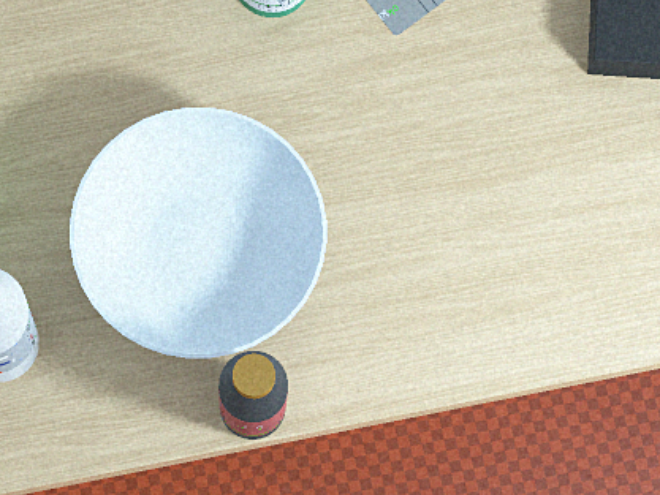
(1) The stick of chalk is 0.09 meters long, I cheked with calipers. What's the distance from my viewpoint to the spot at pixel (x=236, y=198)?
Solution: About 2.17 meters.
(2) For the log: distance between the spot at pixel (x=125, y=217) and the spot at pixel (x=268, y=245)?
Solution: About 0.11 meters.
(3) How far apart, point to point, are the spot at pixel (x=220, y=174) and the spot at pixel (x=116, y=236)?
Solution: About 0.09 meters.
